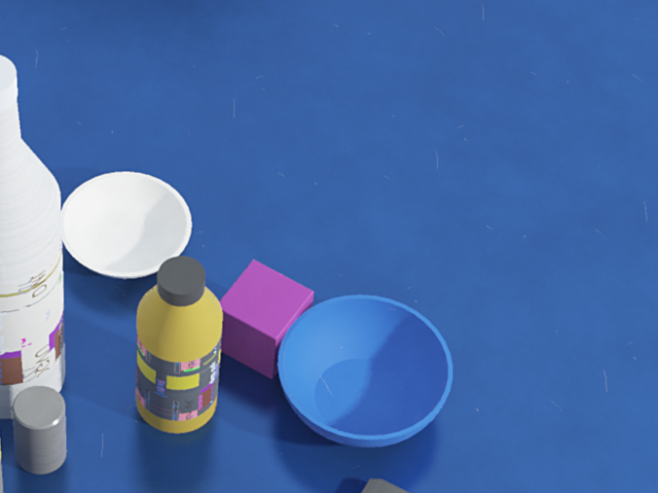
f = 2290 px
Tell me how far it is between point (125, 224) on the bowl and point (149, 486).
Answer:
About 0.2 metres, straight-line.
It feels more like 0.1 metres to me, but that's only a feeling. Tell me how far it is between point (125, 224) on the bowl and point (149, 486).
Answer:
I get 0.2 metres.
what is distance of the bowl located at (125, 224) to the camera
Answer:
Somewhere near 1.6 metres.
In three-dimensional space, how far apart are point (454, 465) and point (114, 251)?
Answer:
0.3 metres or so.
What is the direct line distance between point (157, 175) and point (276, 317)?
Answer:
Around 0.2 metres.
